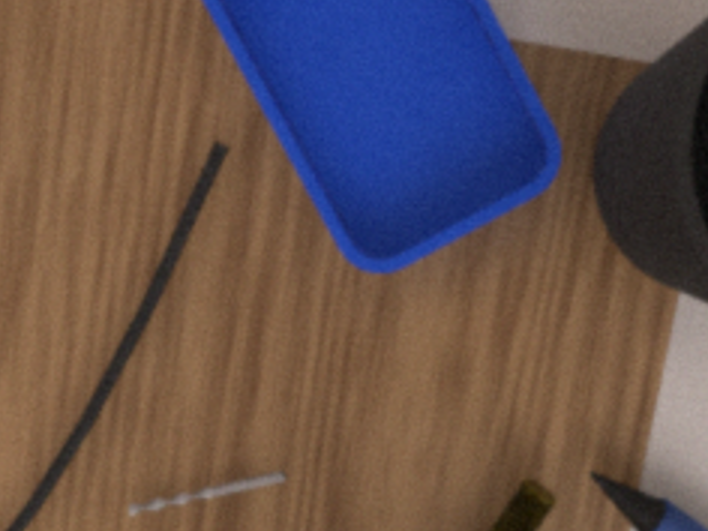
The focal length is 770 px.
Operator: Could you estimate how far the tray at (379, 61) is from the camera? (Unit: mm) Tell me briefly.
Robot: 226 millimeters.
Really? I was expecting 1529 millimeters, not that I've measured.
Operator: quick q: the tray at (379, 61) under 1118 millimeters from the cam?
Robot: yes
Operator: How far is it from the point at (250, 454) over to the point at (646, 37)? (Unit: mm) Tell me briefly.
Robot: Looks like 173 millimeters.
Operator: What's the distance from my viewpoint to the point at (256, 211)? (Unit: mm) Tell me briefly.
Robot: Somewhere near 238 millimeters.
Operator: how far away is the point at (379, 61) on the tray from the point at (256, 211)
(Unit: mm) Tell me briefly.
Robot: Straight line: 58 millimeters.
